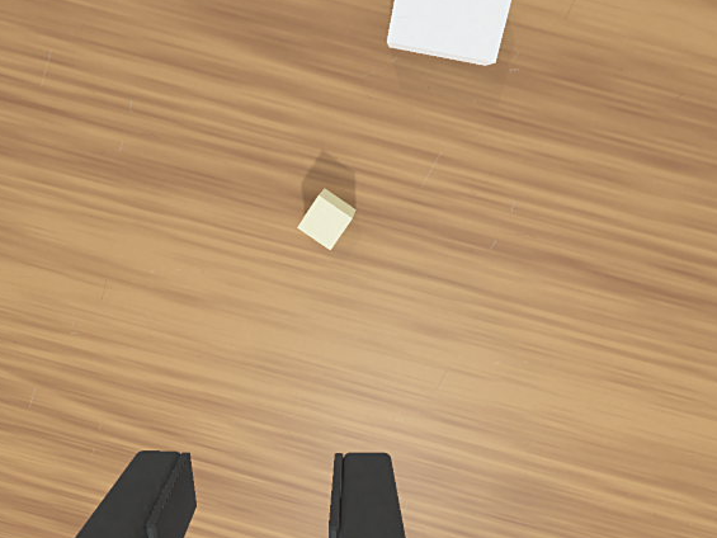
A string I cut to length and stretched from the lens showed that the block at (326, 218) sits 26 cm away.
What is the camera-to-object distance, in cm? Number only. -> 26
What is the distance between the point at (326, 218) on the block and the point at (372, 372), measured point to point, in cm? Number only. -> 10
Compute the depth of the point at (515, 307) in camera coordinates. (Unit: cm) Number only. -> 29
